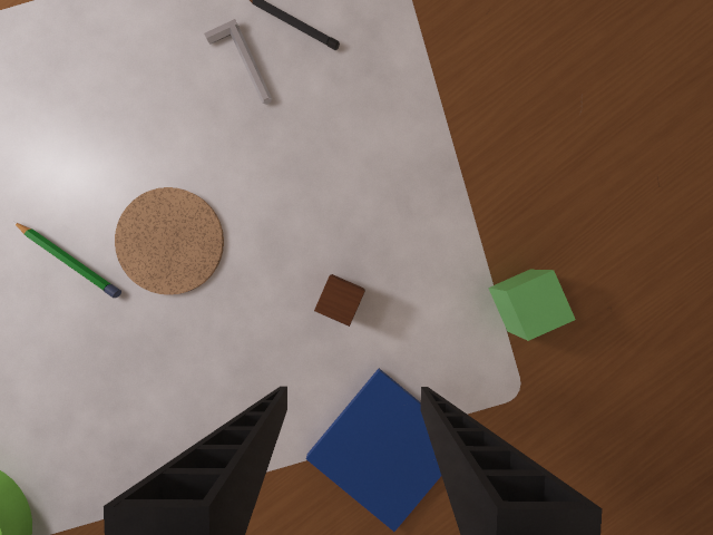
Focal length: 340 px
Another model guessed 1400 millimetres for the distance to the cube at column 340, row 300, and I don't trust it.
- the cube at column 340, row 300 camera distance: 261 millimetres
